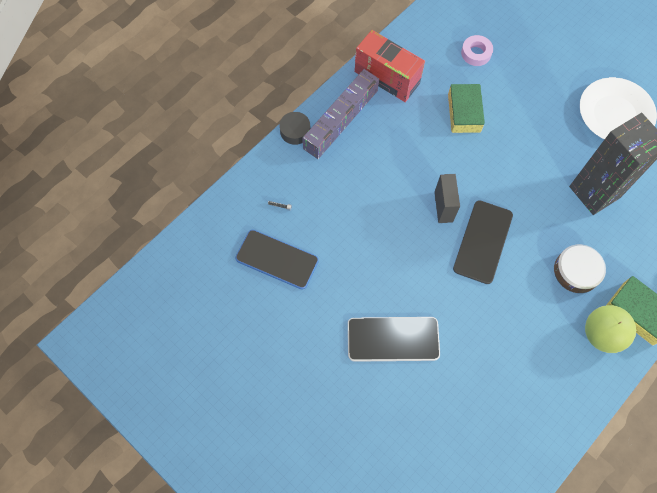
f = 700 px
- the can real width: 0.09 m.
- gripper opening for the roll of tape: 0.06 m.
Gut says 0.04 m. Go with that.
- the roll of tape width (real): 0.06 m.
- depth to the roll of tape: 1.46 m.
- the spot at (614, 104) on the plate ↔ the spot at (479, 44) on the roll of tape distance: 0.3 m.
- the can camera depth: 1.26 m.
